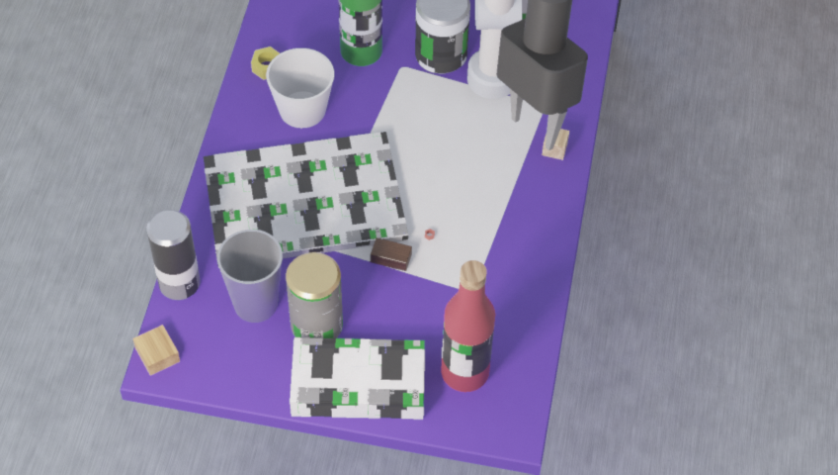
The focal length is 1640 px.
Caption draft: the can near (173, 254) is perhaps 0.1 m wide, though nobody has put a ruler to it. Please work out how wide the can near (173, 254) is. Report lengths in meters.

0.05 m

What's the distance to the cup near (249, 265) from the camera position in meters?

2.07 m

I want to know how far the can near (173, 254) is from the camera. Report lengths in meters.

2 m

